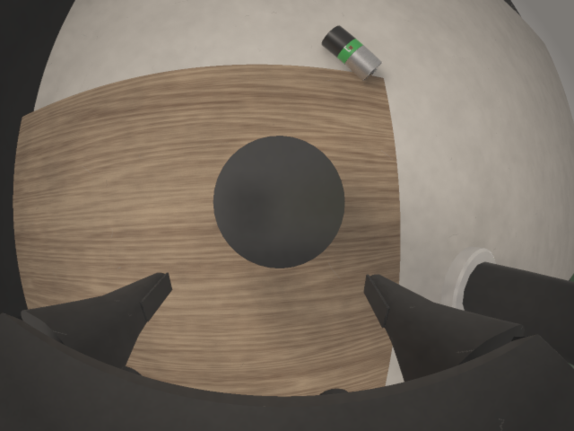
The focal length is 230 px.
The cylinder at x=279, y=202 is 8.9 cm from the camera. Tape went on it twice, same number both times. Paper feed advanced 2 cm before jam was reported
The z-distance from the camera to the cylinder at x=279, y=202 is 8.9 cm.
